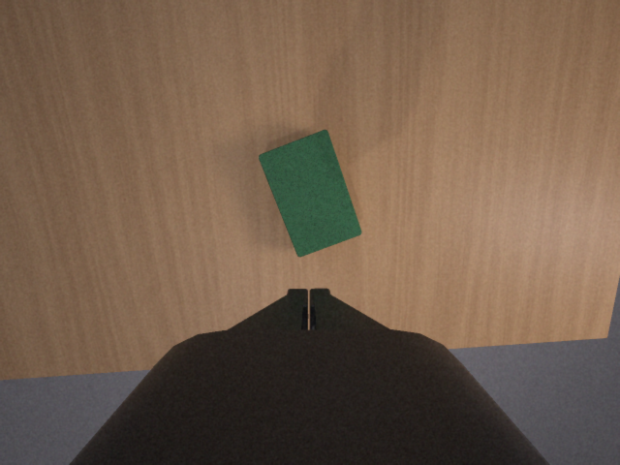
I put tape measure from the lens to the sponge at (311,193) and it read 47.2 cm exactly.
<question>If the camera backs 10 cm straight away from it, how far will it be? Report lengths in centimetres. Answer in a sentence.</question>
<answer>It works out to 57.2 cm.</answer>
